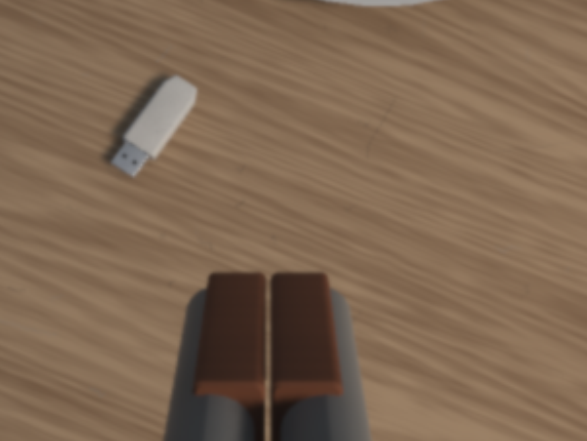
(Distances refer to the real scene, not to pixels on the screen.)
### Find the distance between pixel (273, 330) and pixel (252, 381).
11 millimetres

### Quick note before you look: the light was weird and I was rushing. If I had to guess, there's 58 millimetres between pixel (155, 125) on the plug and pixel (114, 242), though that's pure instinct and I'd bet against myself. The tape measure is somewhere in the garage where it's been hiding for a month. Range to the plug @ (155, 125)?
346 millimetres

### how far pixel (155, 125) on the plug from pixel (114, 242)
55 millimetres

